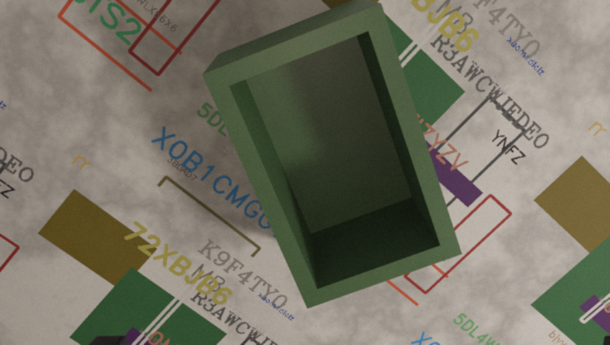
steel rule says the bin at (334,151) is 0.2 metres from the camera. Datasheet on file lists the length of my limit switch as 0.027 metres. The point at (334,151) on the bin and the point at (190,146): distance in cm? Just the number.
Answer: 5.2
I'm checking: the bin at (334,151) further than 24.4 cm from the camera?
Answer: No
